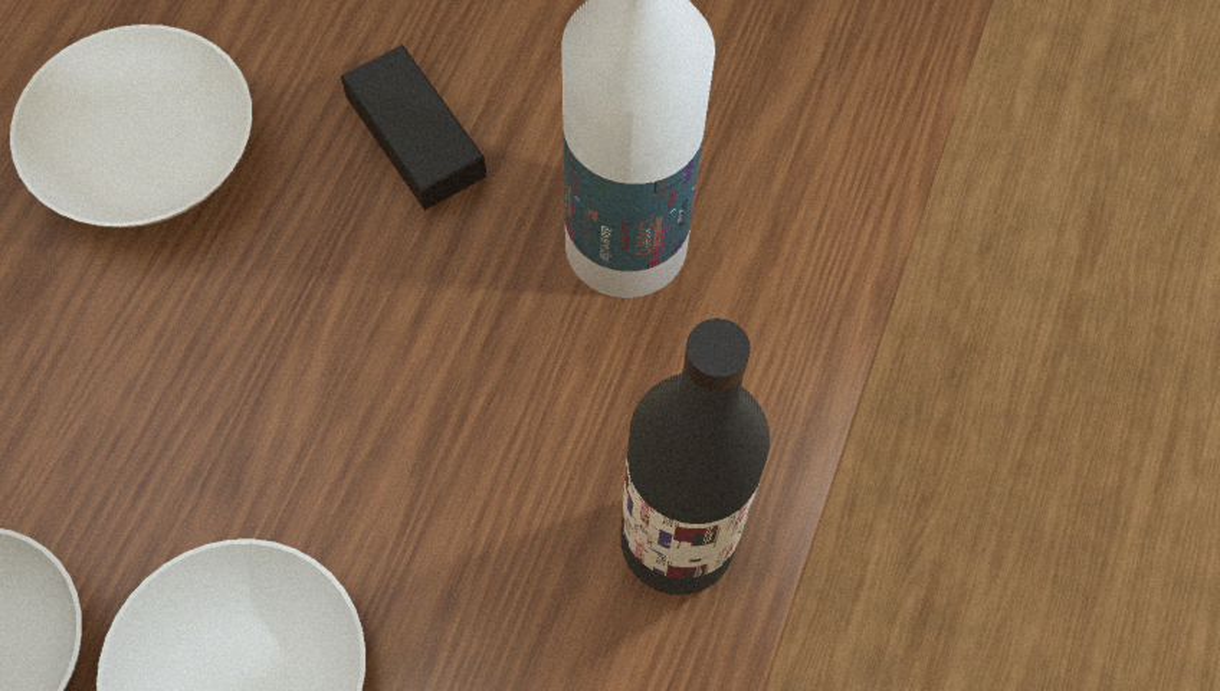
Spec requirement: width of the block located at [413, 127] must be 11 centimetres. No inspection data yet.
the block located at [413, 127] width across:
5.7 centimetres
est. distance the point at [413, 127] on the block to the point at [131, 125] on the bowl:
21.4 centimetres
